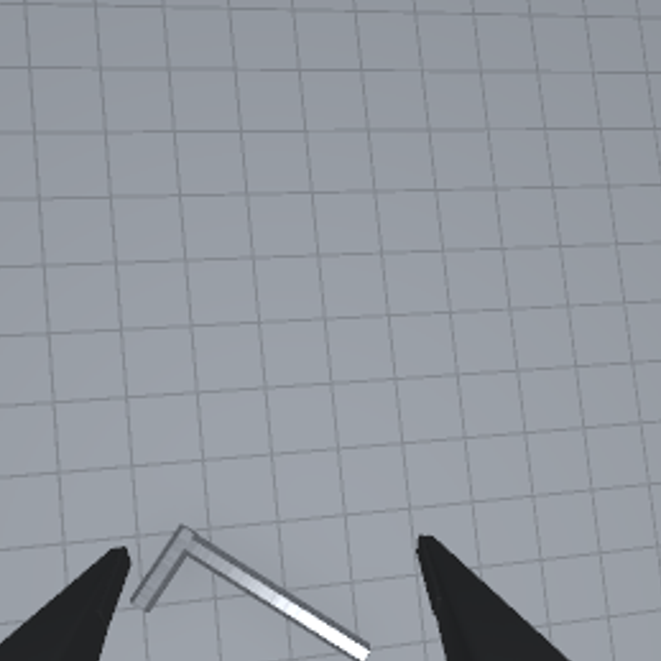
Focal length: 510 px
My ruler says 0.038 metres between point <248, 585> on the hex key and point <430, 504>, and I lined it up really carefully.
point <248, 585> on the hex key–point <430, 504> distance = 0.038 metres
